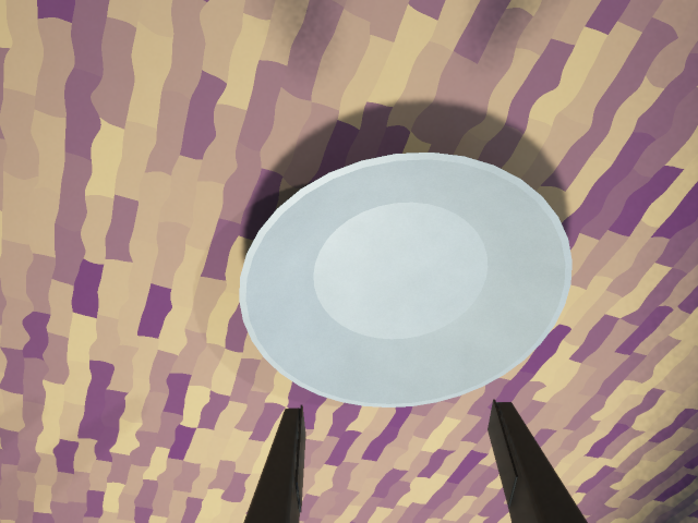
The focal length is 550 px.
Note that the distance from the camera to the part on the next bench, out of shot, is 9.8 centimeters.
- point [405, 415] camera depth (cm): 34.4
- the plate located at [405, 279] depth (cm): 27.3
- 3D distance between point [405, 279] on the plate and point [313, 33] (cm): 12.3
